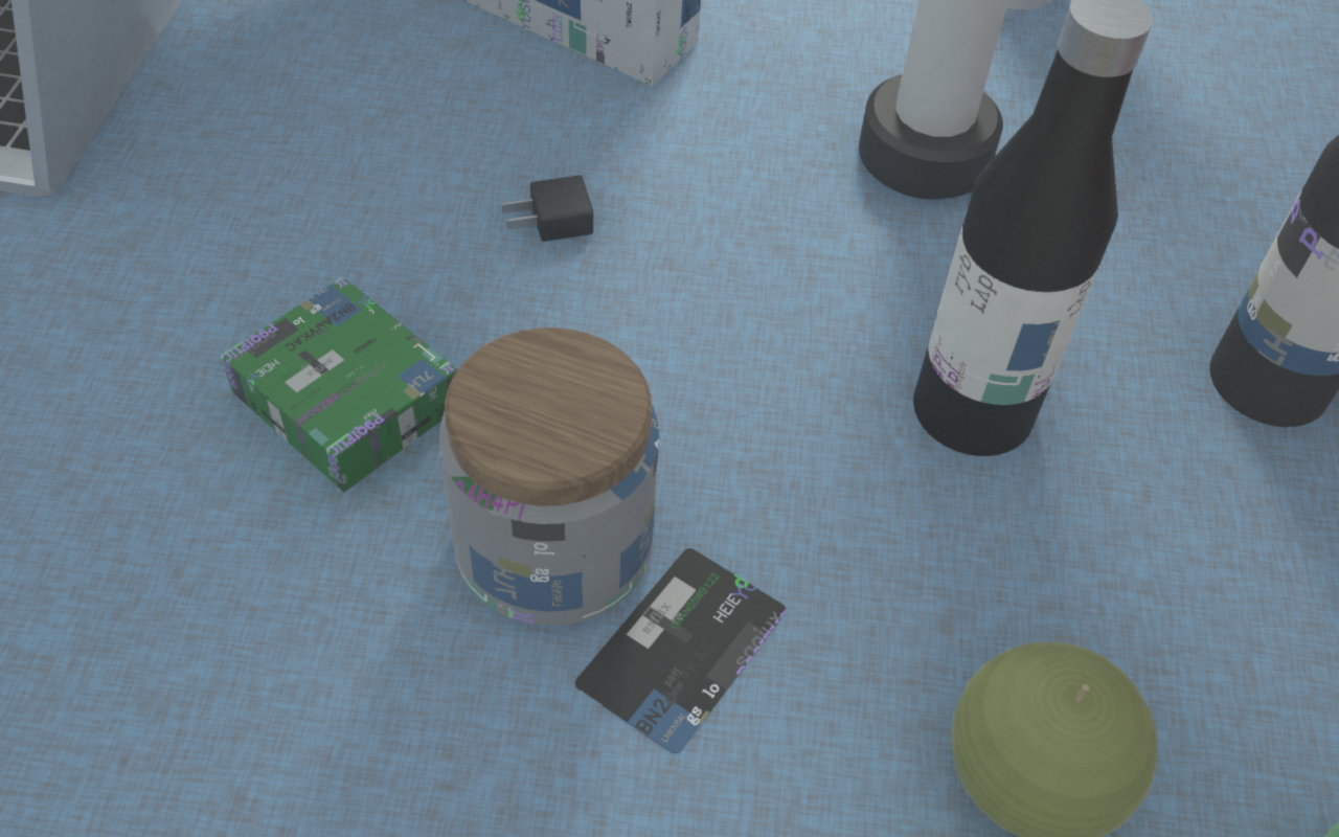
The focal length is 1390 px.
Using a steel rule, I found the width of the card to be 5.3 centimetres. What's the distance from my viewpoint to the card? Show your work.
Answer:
True size = 5.3 cm (your figure)
Endpoints: (634, 611), (730, 684)
Apparent size = sqrt((730 - 634)**2 + (684 - 611)**2) = 121 px
Depth = focal length * true size / apparent size = 1390 * 5.3 / 121 = 60.9 cm
